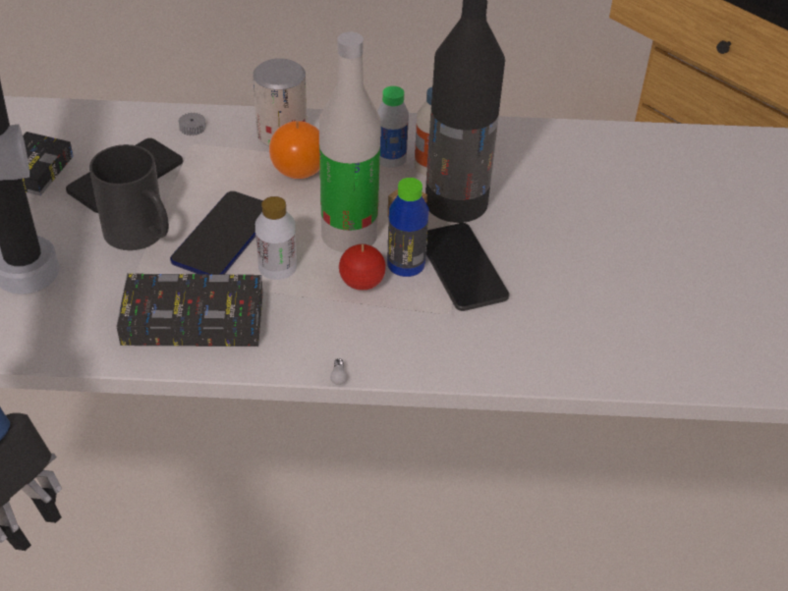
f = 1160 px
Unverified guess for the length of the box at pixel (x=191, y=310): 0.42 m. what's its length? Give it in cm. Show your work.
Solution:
Depth ≈ 140.5 cm
Endpoints: (120, 310), (260, 310)
Apparent span = 260 - 120 = 140 px
True span = depth * apparent span / focal length = 140.5 * 140 / 1160 = 17.0 cm
